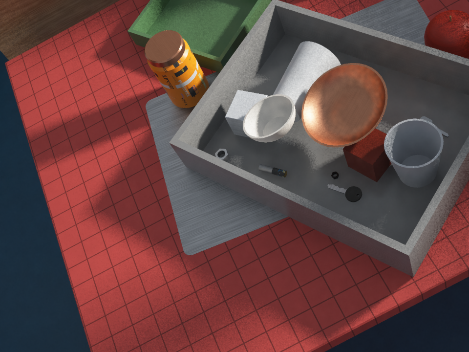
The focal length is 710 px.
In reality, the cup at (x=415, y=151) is 8 centimetres wide.
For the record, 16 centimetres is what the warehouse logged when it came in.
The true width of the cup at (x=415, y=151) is 16 centimetres.
